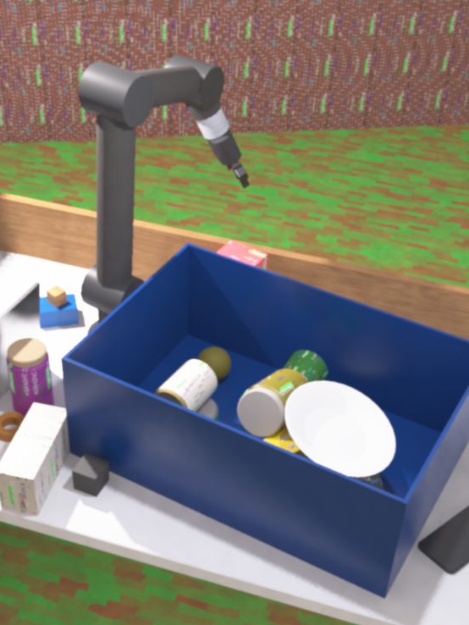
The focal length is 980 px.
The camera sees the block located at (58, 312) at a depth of 1.98 m.
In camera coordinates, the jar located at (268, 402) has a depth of 1.55 m.
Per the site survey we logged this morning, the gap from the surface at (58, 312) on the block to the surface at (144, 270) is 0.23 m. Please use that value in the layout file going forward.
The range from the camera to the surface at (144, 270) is 2.11 m.
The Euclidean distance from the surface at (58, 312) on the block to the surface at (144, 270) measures 0.23 m.
